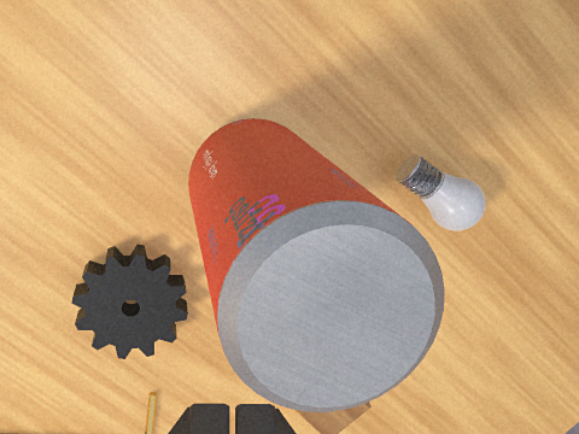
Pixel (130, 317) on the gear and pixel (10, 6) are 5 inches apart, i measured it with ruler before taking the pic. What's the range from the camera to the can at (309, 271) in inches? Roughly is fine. 5 inches
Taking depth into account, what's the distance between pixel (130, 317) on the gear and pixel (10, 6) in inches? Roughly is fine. 5 inches
